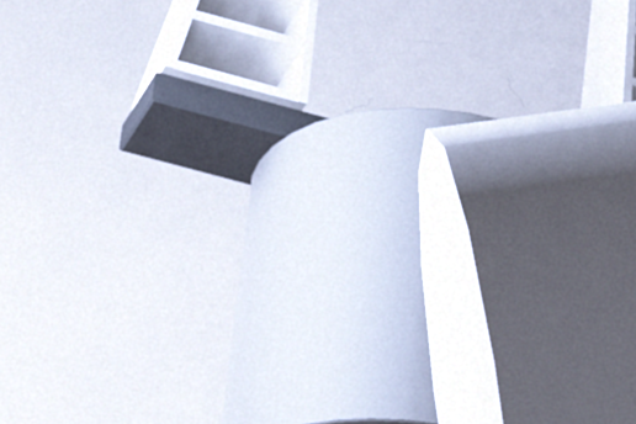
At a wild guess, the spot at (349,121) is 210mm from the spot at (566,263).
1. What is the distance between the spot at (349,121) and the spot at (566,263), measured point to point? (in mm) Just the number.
187
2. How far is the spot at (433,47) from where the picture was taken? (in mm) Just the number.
1039
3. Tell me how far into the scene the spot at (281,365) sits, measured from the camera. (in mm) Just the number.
782
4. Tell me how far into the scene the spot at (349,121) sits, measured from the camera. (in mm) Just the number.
801
